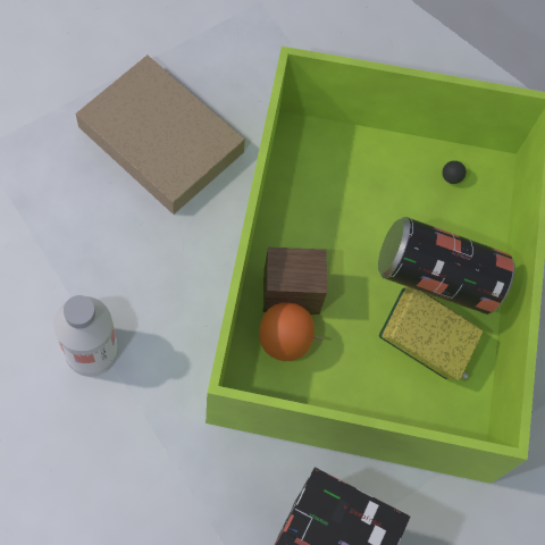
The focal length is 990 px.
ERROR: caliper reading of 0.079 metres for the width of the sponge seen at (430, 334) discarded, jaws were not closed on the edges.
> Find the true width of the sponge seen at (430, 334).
about 0.064 metres
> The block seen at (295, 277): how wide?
about 0.065 metres
